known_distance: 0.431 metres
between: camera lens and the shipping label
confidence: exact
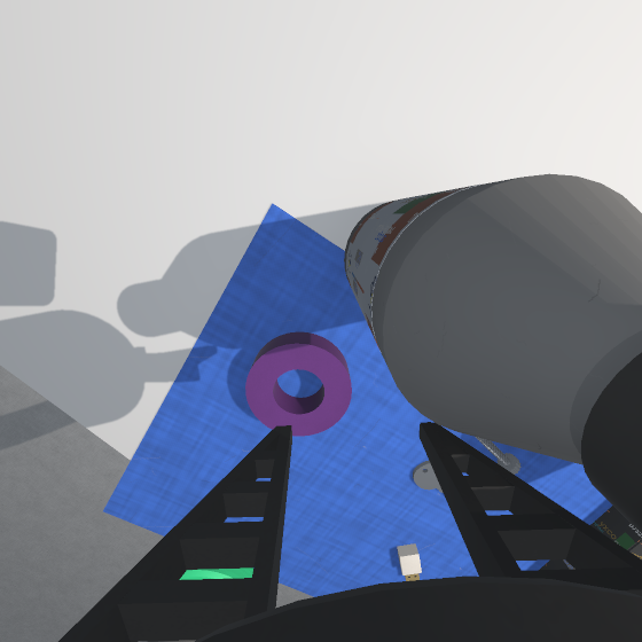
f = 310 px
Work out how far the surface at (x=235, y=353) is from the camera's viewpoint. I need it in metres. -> 0.204 metres
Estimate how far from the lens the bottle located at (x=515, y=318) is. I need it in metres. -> 0.05 metres
